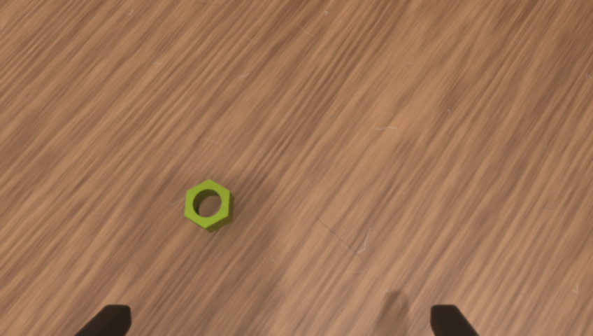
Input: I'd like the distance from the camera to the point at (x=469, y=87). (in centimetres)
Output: around 20.7 cm
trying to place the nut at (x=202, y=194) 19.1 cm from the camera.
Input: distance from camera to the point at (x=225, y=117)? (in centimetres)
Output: around 21.2 cm
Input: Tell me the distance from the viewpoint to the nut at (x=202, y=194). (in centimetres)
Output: around 19.7 cm
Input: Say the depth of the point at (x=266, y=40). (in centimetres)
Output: around 22.3 cm
